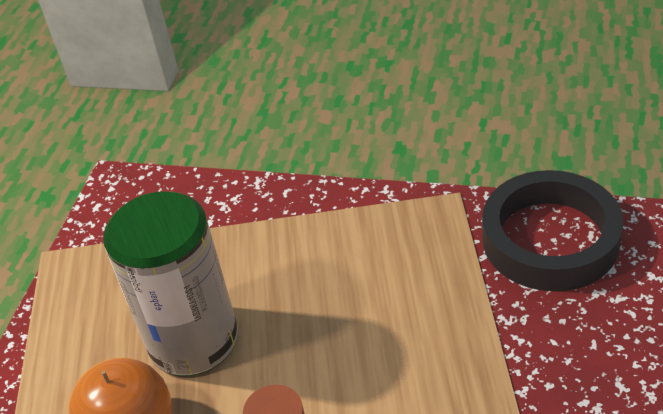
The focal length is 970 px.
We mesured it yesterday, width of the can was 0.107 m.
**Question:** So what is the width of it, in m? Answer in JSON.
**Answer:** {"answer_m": 0.107}

